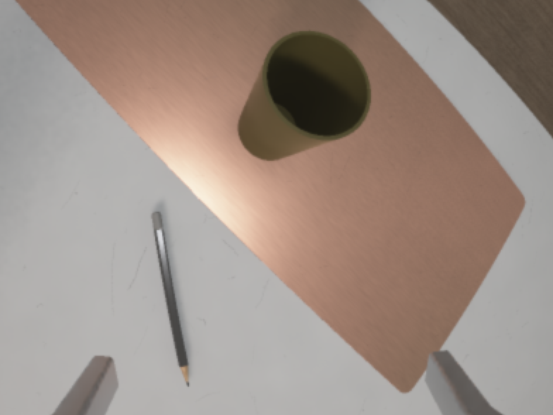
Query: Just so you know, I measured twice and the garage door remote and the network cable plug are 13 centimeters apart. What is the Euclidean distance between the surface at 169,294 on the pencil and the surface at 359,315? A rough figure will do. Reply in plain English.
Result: Roughly 17 centimeters.
